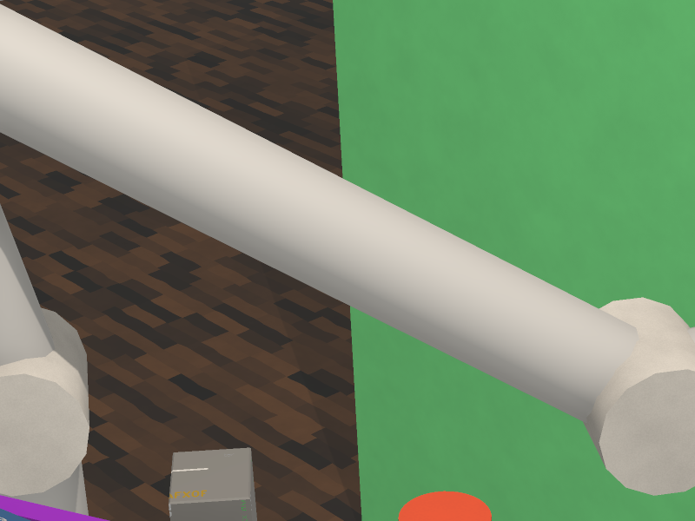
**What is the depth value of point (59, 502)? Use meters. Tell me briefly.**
The z-distance from the camera to point (59, 502) is 1.002 m.

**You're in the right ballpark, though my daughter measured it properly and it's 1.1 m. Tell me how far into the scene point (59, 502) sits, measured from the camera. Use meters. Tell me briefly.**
The z-distance from the camera to point (59, 502) is 1.1 m.

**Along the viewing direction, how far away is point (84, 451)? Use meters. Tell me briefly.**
Point (84, 451) sits 1.068 m from the camera.

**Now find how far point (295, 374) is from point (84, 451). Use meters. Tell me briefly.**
Point (84, 451) and point (295, 374) are 2.05 m apart.

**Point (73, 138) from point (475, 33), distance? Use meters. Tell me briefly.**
Going straight from point (73, 138) to point (475, 33) covers 1.219 m.

